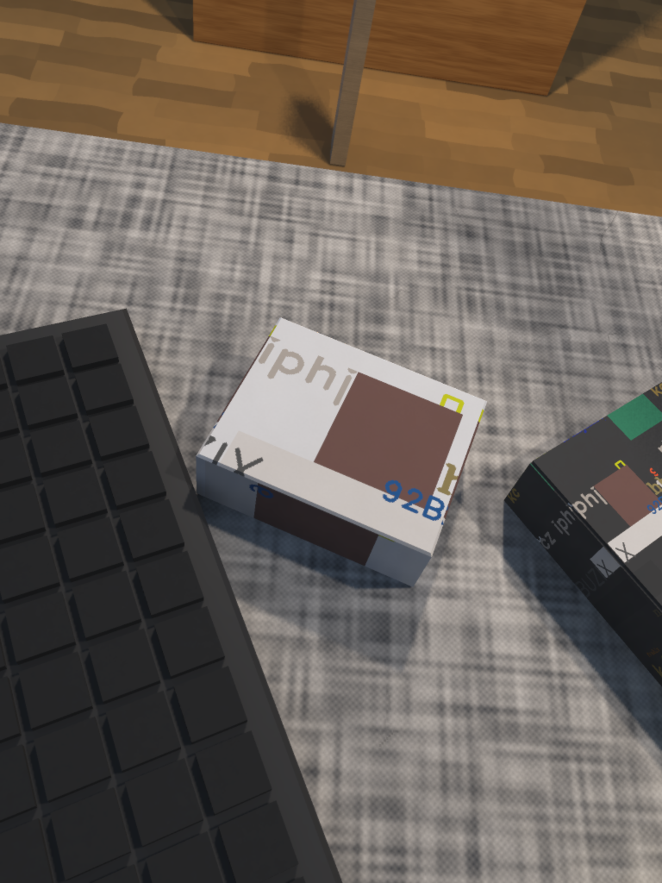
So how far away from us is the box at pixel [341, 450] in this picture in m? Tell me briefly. Close to 0.252 m.
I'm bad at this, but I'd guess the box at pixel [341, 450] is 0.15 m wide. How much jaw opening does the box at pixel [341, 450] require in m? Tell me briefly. Just about 0.08 m.
